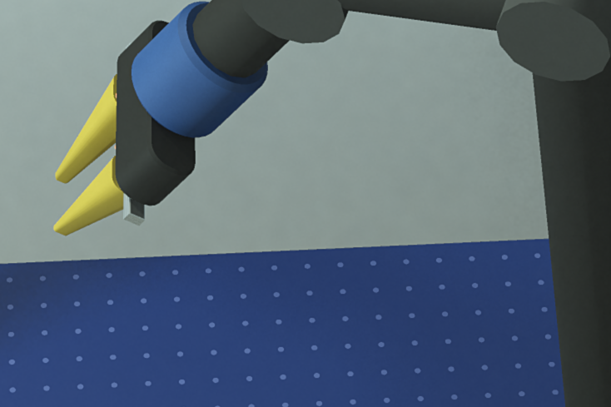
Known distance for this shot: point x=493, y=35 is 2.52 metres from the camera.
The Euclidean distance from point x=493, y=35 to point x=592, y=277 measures 0.84 metres.
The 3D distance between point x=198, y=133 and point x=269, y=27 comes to 0.08 metres.
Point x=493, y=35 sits 2.52 metres from the camera.
